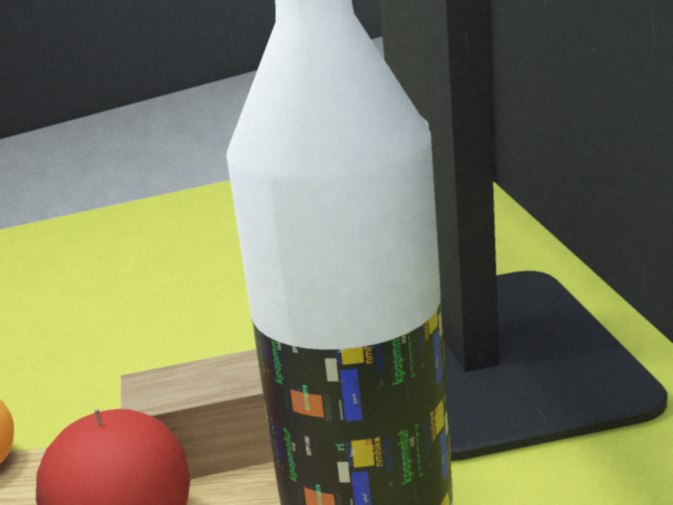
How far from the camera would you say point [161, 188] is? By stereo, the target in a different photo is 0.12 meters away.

2.957 meters

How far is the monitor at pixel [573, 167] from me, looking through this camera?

0.472 meters

